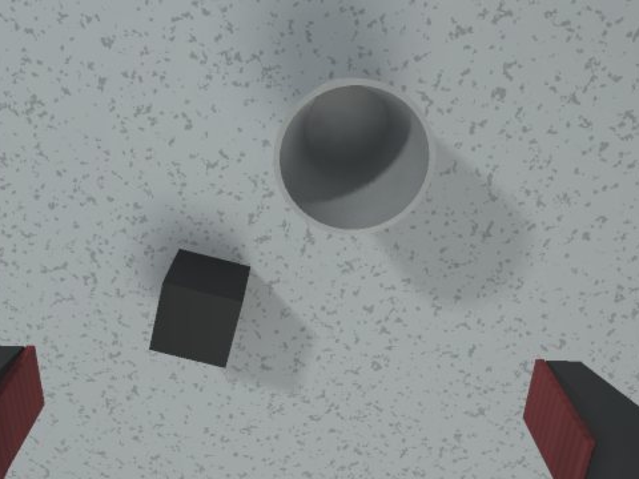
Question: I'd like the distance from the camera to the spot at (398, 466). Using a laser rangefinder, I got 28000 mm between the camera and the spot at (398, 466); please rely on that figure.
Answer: Roughly 463 mm. The 28000 mm figure must have the wrong number or unit.

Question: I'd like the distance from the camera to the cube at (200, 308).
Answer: Approximately 356 mm.

